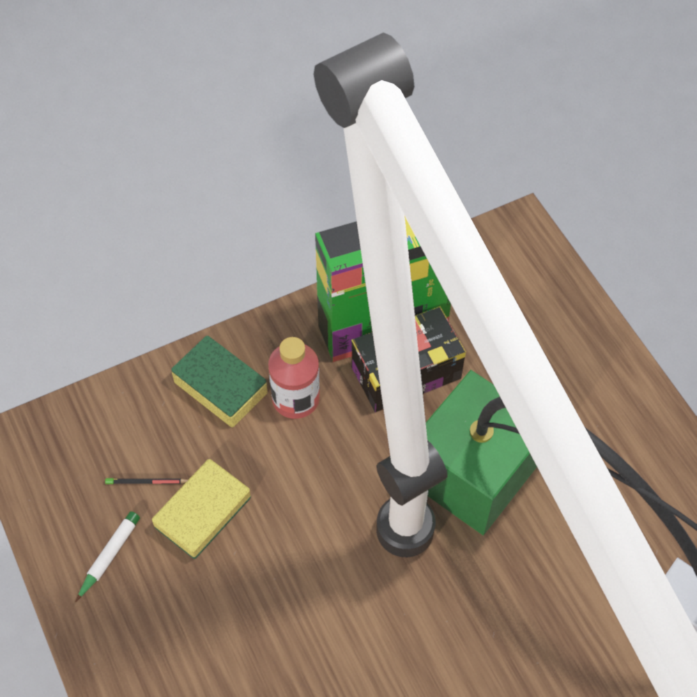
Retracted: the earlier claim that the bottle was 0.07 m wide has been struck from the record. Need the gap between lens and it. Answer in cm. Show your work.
Real size ≈ 5.9 cm
Edge pixels: (270, 379), (318, 376)
Size in pixels = √((318 - 270)² + (379 - 376)²) = 48 px
Focal length ≈ 1210 px
Depth = focal length · real size / size in pixels = 1210 · 5.9 / 48 = 148.7 cm
